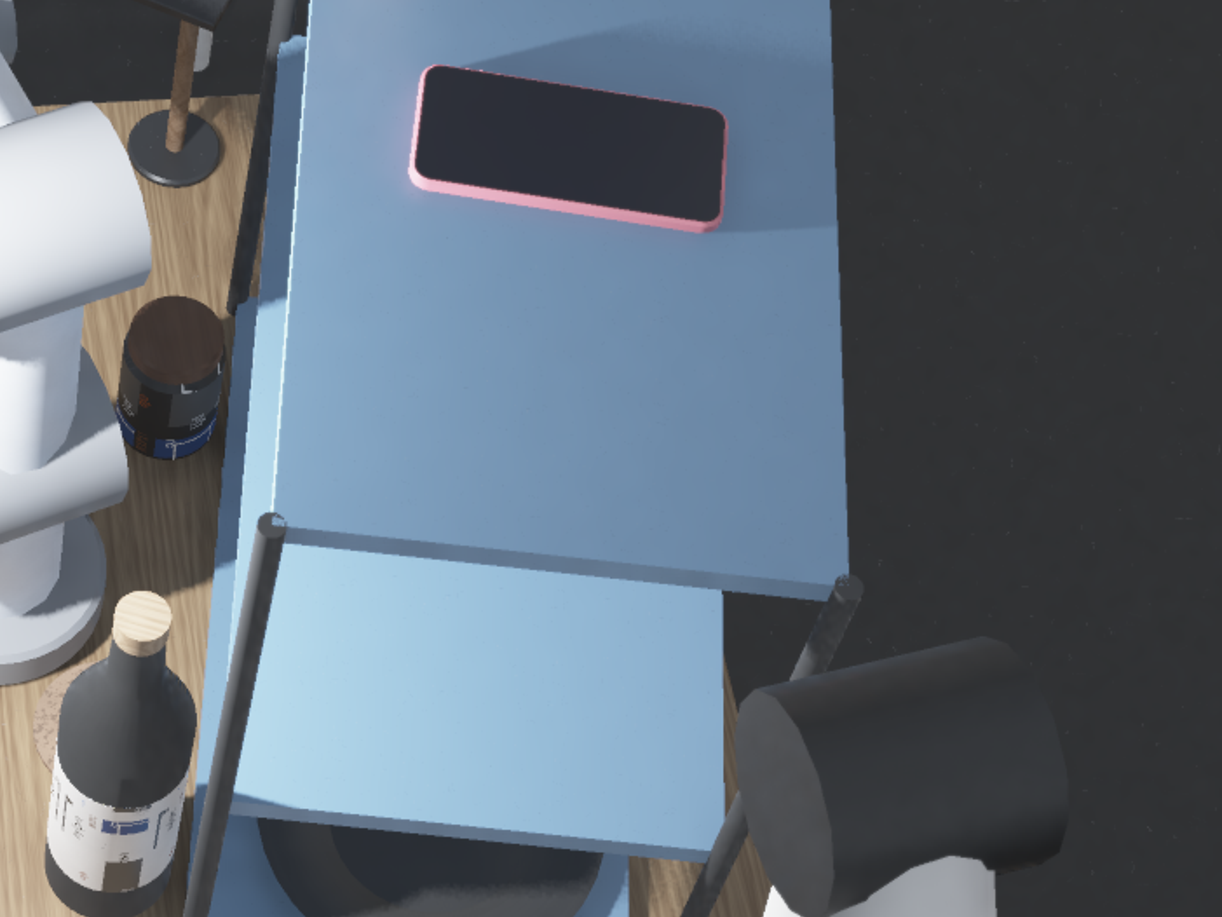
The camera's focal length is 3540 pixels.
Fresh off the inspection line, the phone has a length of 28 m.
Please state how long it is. That 28 m doesn't fit this picture. I'd estimate 0.15 m.
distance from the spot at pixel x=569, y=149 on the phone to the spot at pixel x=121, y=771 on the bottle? Roughly 0.46 m.
